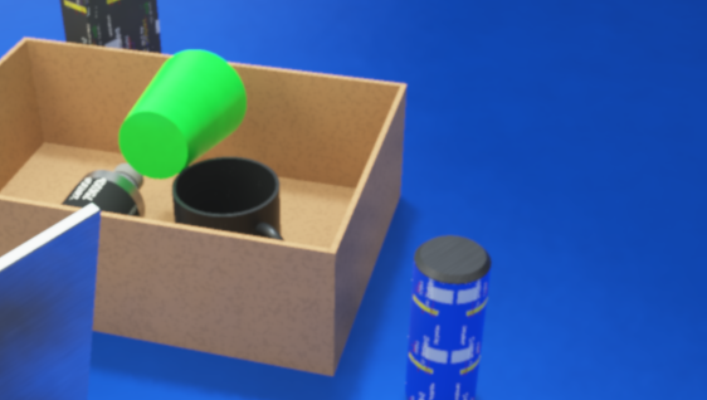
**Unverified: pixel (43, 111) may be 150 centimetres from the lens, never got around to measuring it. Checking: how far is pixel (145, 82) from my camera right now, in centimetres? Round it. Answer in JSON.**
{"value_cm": 103}

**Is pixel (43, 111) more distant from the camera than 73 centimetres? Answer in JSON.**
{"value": true}

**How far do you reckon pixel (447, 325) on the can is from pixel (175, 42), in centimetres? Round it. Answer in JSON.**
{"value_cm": 69}

